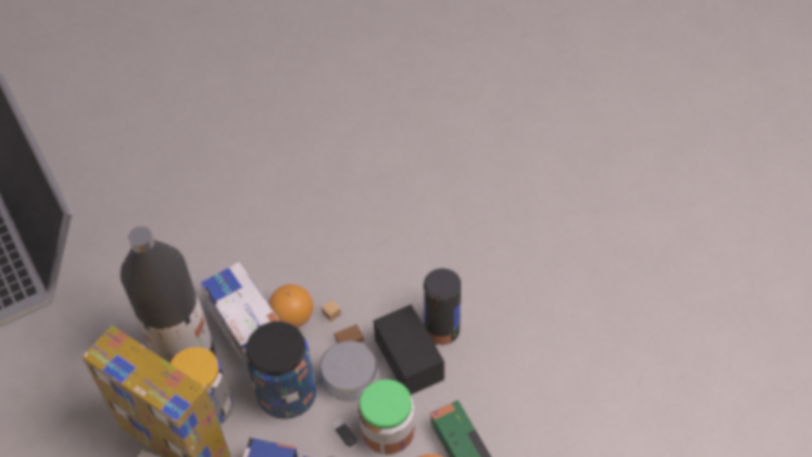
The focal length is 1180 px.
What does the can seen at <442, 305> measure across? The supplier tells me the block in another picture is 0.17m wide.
0.05m

